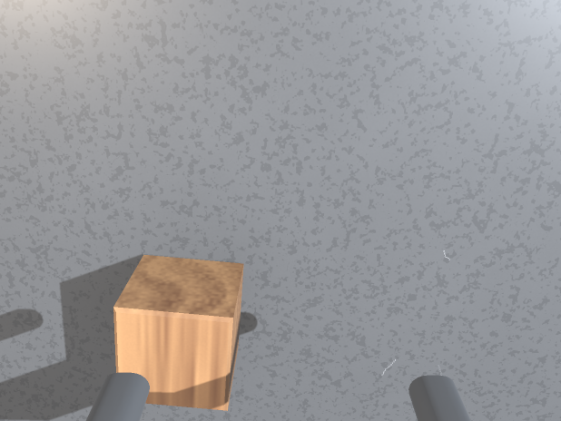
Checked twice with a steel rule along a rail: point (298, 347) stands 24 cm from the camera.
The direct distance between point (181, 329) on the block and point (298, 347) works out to 7.1 cm.
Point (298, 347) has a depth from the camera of 24 cm.
